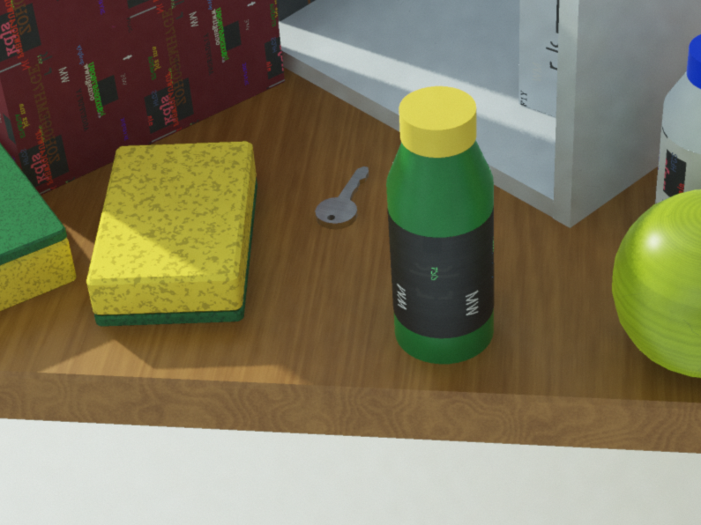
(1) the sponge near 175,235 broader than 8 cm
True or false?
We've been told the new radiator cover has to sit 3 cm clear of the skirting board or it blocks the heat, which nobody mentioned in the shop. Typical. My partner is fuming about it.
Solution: False
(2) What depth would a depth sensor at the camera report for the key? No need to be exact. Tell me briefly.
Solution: 73 cm from the camera.
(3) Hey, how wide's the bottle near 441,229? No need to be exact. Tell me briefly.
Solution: The bottle near 441,229: about 4 cm.
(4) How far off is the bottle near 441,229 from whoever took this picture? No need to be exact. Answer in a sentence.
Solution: It's roughly 61 cm from the lens.
